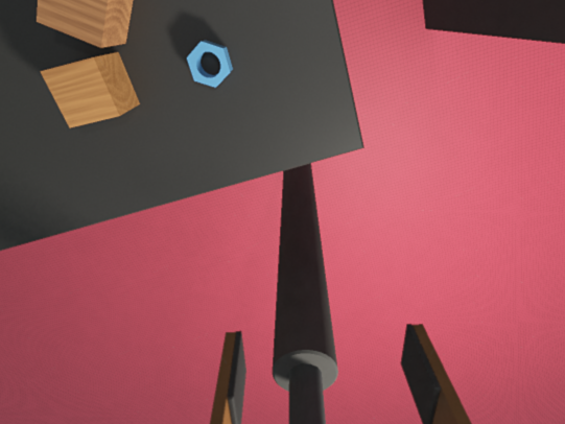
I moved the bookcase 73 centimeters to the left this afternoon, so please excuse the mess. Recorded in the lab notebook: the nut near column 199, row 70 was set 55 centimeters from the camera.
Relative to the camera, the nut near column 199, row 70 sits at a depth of 55 centimeters.
